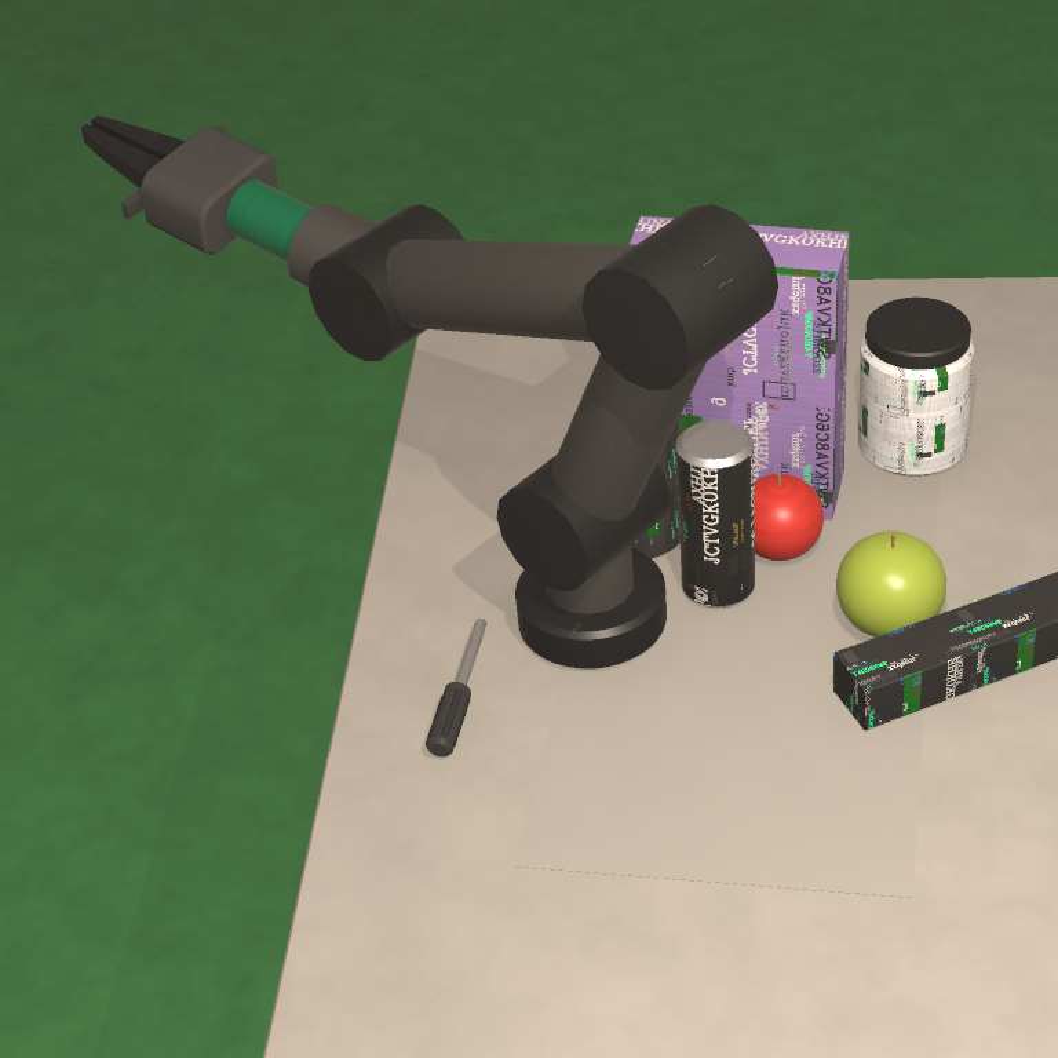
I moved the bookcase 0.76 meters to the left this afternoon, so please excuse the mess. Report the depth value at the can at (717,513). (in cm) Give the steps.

Real span ~ 5.1 cm
Endpoints: (679, 514), (753, 513)
Span in pixels = sqrt((753 - 679)**2 + (514 - 513)**2) = 74 px
Focal length ~ 2110 px
Depth = focal length * real span / span in pixels = 2110 * 5.1 / 74 = 145.4 cm
